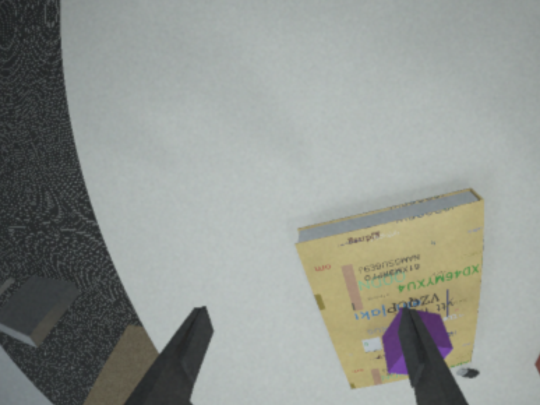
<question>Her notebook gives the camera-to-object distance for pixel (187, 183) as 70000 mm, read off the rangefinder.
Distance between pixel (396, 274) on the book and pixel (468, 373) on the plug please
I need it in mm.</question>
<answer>The distance is about 234 mm.</answer>
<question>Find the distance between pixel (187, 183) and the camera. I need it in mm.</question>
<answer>That 70000 mm doesn't fit this picture. I'd estimate 237 mm.</answer>
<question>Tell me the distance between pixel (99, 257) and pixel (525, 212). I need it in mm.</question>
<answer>Looks like 1635 mm.</answer>
